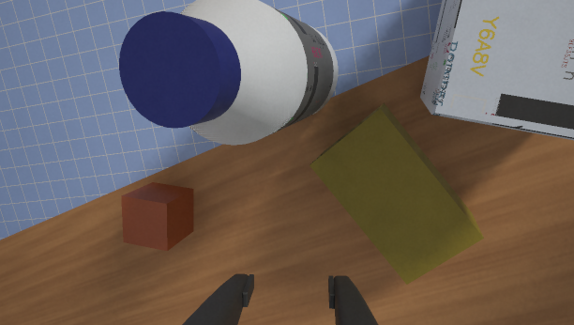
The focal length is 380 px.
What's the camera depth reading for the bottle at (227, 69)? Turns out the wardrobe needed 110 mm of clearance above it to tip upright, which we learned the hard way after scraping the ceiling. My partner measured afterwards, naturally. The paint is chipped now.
103 mm

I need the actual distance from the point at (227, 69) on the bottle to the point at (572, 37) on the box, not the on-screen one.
94 mm

